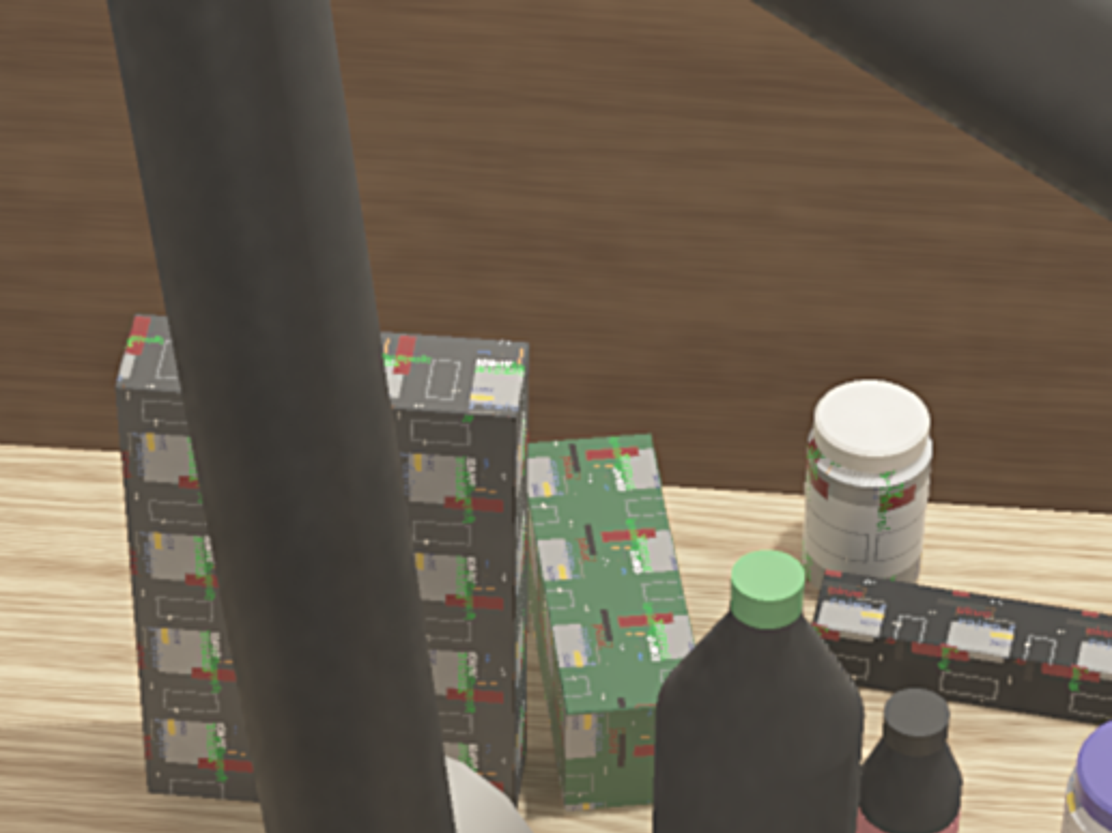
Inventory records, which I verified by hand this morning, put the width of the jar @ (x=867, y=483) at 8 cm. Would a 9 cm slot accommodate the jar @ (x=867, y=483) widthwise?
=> Yes.
